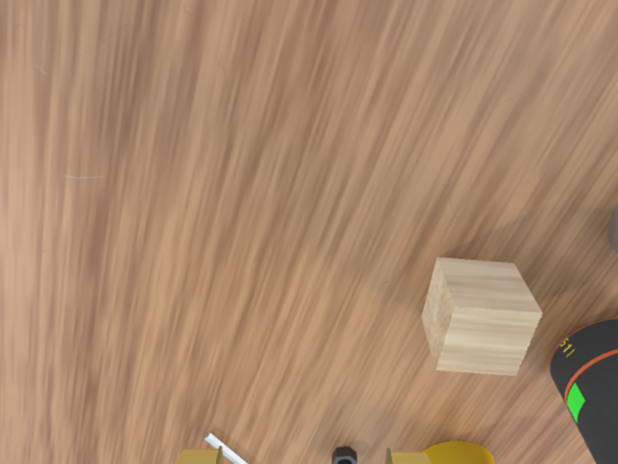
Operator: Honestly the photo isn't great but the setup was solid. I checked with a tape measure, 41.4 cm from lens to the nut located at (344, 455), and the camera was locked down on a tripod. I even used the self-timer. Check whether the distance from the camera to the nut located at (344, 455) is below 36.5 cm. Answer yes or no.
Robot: no
